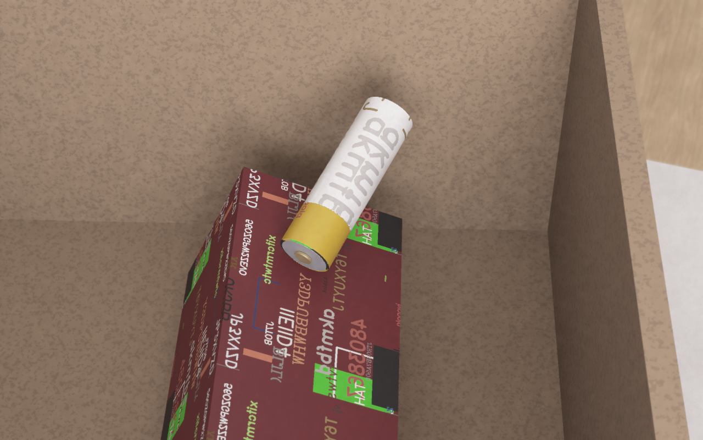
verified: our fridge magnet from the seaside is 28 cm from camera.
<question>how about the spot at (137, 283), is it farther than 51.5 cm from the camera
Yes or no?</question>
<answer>Yes</answer>
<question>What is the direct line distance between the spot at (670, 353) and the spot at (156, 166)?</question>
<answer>30.6 cm</answer>
